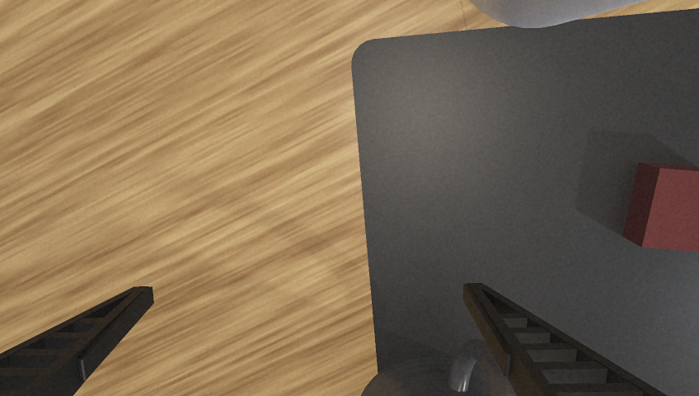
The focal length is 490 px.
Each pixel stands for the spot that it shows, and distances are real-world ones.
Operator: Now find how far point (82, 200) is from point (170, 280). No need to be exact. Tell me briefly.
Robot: Estimated: 6 cm.
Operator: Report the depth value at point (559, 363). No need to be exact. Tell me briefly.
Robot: Depth: 9 cm.
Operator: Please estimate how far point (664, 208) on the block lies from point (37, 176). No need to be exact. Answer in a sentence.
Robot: I'd say 31 cm.
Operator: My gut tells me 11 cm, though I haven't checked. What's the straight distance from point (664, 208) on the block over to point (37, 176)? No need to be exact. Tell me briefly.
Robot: roughly 31 cm
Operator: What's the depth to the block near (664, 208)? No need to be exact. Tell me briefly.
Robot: 23 cm.
